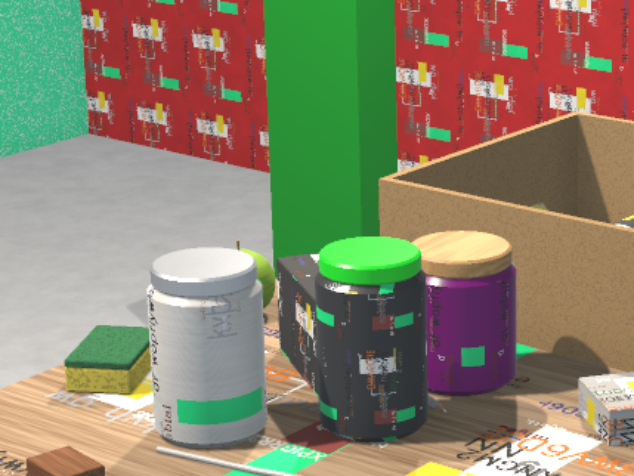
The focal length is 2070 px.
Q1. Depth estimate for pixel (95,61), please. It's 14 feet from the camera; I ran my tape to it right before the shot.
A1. 14 feet.

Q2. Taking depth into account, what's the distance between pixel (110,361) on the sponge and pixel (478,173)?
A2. I get 1 foot.

